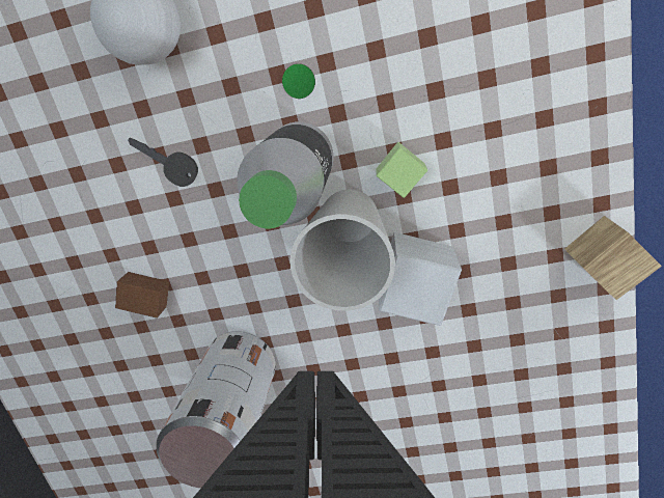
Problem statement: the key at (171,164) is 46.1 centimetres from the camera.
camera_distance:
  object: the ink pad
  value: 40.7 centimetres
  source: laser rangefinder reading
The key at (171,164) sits 46.1 centimetres from the camera.
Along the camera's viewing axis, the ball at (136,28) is 36.3 centimetres out.
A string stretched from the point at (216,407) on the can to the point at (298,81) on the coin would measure 28.8 centimetres.
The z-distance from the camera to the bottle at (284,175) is 31.8 centimetres.
